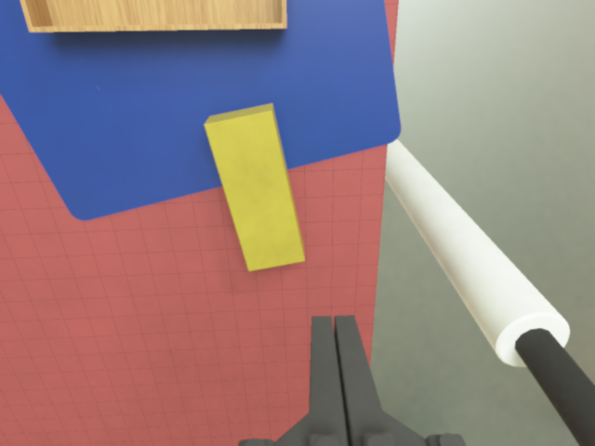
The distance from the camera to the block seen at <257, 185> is 36.9 centimetres.
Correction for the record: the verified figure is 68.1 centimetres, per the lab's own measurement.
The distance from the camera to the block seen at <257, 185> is 68.1 centimetres.
